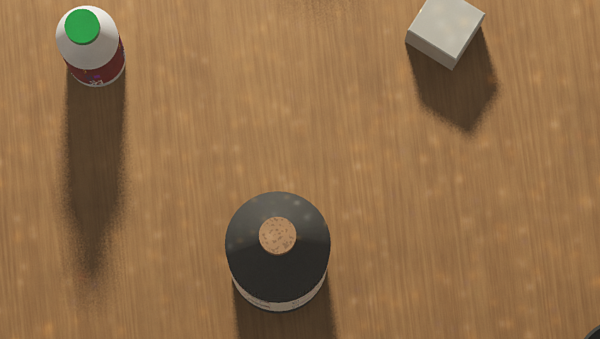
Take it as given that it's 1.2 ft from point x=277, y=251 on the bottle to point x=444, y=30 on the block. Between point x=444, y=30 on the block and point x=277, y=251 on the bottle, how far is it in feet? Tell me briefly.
1.2 ft

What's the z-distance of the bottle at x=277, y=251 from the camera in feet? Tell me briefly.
Depth: 6.7 ft.

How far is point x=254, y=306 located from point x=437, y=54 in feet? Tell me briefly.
It comes to 0.9 ft.

